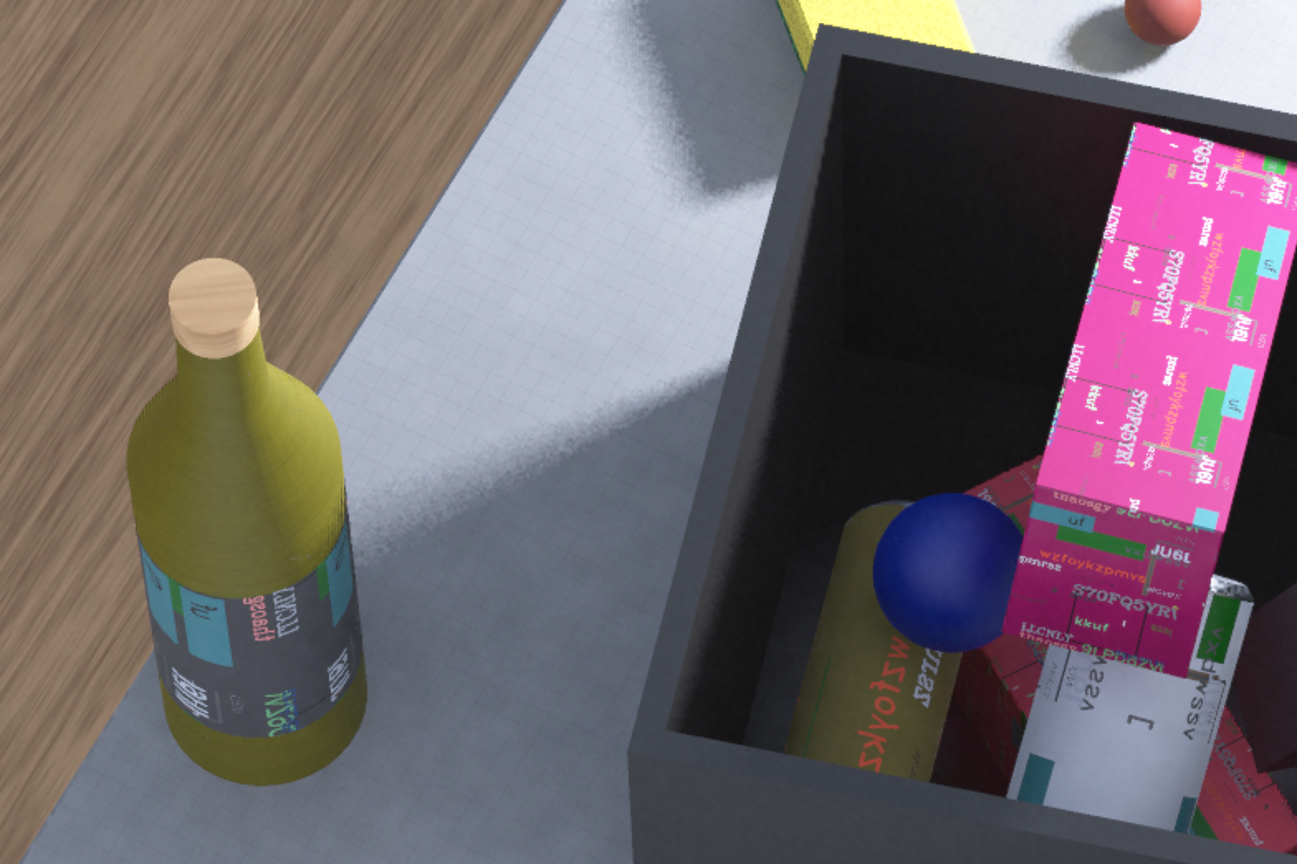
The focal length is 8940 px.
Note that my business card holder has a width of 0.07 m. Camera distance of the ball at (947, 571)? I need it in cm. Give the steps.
Actual size ≈ 5.0 cm
Endpoints: (876, 556), (1012, 585)
Apparent size = √((1012 - 876)² + (585 - 556)²) = 139 px
Distance from the camera = focal length × actual size / apparent size = 8940 × 5.0 / 139 = 321.6 cm
